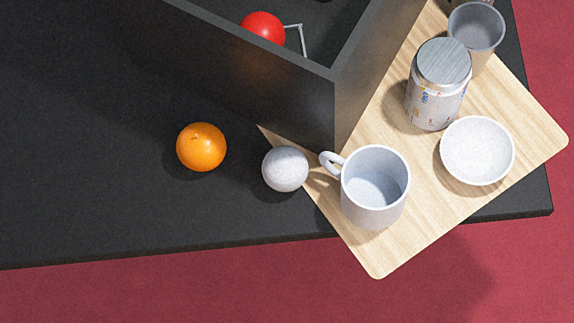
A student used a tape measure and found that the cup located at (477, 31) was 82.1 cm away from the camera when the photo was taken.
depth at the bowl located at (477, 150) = 80.4 cm
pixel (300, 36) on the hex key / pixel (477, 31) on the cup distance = 19.3 cm
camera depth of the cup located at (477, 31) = 82.1 cm
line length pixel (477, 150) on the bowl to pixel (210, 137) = 27.9 cm
